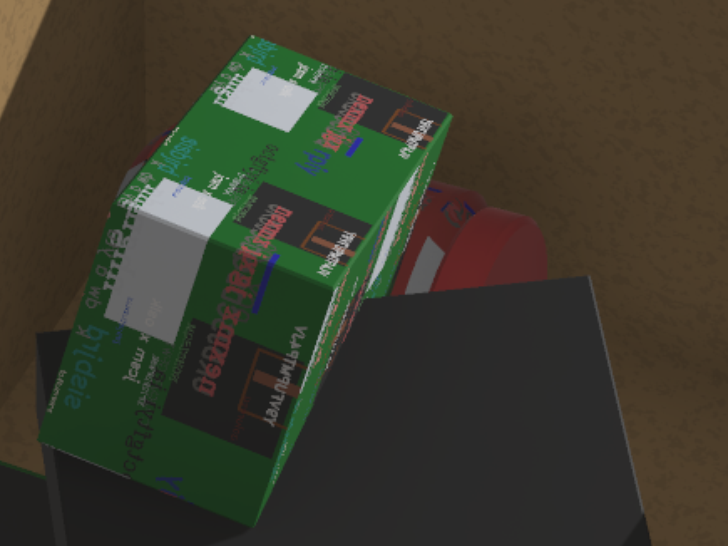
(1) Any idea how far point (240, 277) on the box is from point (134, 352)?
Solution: About 0.04 m
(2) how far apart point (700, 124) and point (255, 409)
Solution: About 0.22 m
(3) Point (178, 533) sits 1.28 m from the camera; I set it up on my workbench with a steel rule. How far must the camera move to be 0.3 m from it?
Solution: 0.98 m
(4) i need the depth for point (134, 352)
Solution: About 1.27 m
